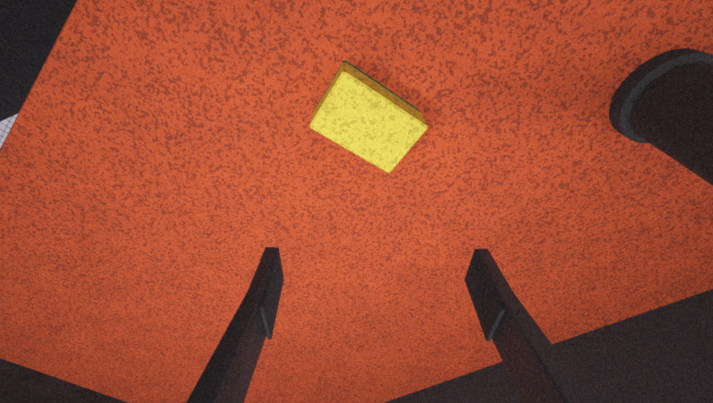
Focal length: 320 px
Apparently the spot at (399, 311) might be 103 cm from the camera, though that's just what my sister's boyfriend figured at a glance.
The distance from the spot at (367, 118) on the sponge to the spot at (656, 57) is 28 cm.
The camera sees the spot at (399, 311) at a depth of 56 cm.
